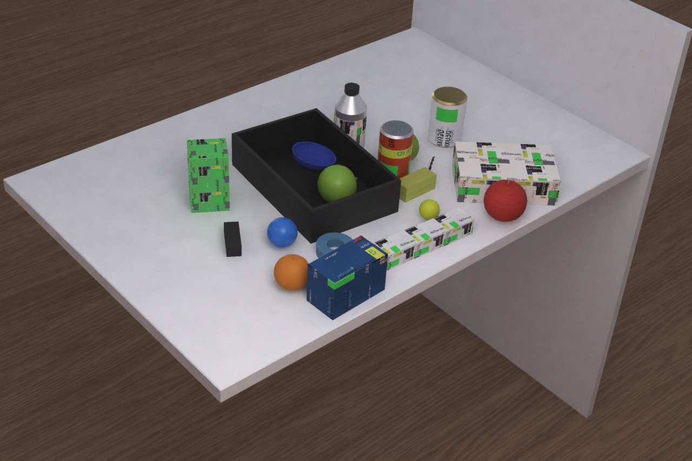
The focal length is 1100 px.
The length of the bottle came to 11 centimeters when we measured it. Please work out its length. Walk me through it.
Real size = 11.0 cm (given)
No estimate is needed, so the answer is 11.0 cm.
